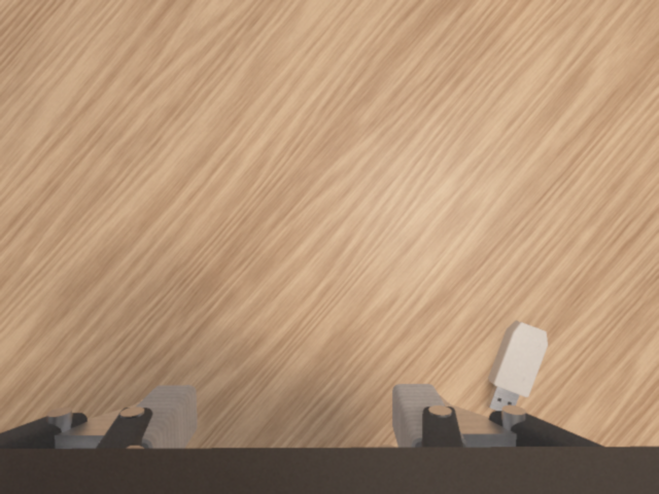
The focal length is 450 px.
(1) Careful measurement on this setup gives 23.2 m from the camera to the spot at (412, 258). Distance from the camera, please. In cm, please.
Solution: About 23.2 centimetres, going by the photo. Is 23.2 m a typo?
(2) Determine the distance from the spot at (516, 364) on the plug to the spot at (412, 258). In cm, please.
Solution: Around 7.2 centimetres
